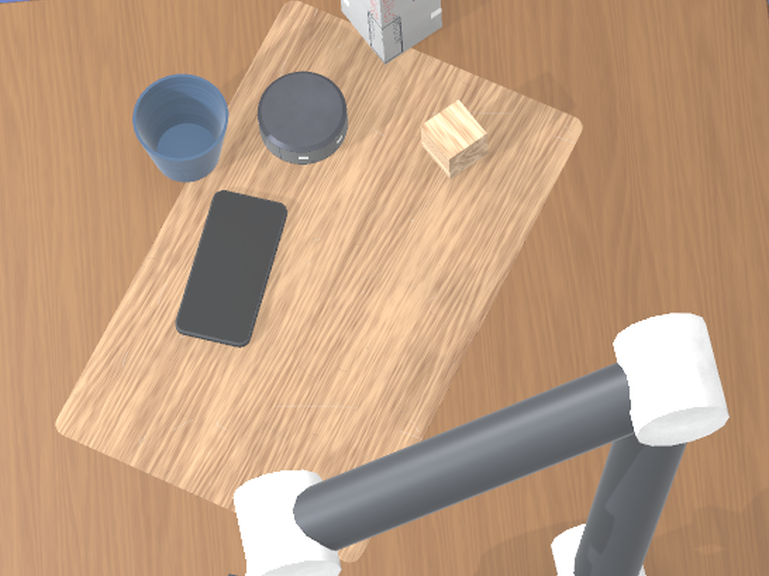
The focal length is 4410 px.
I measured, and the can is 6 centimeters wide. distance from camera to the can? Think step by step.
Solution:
Real size ≈ 6.0 cm (given)
Opposite edges: (258, 118), (347, 118)
Size in pixels = 347 - 258 = 89 px
Depth = focal length × real size / size in pixels = 4410 × 6.0 / 89 = 297.3 cm
